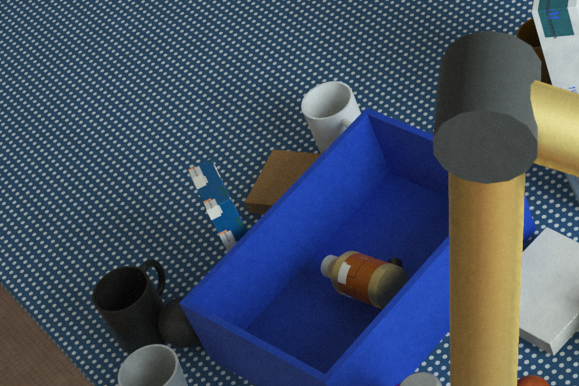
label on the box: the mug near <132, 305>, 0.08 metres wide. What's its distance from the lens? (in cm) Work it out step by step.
Real size ≈ 8.0 cm (given)
Edge pixels: (102, 317), (161, 299)
Apparent size = √((161 − 102)² + (317 − 299)²) = 62 px
Focal length ≈ 1730 px
Depth = focal length × real size / apparent size = 1730 × 8.0 / 62 = 223.2 cm
